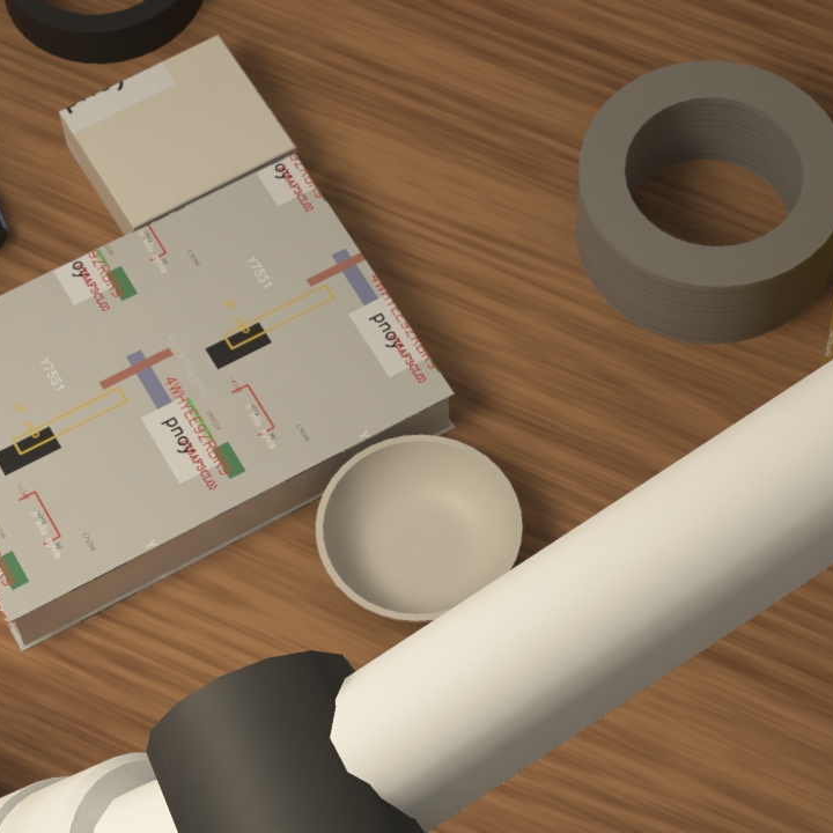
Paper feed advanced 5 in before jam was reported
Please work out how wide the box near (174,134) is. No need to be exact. 3 in
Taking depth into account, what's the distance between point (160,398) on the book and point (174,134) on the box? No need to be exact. 5 in
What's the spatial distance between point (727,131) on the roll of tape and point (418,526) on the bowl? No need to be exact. 9 in
